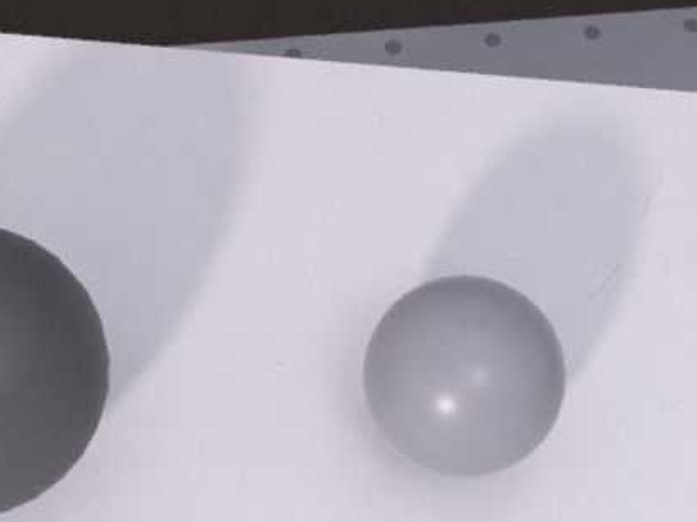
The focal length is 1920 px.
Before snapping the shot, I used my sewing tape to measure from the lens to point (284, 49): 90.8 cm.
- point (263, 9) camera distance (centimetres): 109.3
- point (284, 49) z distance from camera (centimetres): 90.8
